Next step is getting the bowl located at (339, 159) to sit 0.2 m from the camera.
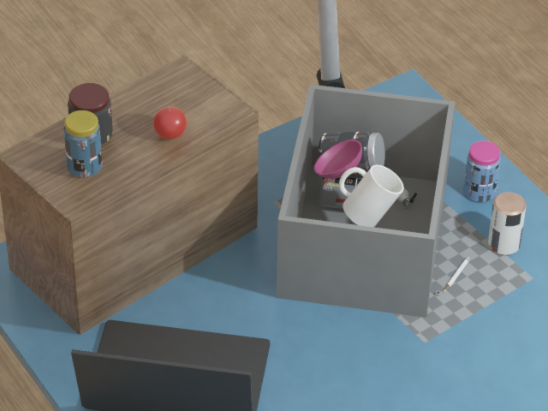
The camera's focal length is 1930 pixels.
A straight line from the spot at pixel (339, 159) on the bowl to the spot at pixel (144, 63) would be 1.85 m long.
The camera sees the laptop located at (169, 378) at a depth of 3.48 m.
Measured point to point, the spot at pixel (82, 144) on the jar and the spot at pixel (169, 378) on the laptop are 0.46 m apart.
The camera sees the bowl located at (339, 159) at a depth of 3.89 m.
